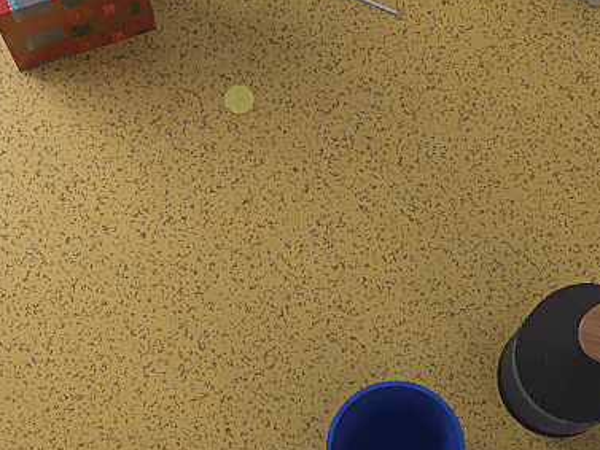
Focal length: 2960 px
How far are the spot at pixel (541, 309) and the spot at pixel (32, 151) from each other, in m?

In the real scene, the spot at pixel (541, 309) and the spot at pixel (32, 151) are separated by 0.38 m, point to point.

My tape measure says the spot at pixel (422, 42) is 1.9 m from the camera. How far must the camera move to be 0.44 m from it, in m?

That would be 1.46 m.

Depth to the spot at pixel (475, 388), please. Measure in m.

In camera coordinates, the spot at pixel (475, 388) has a depth of 1.87 m.

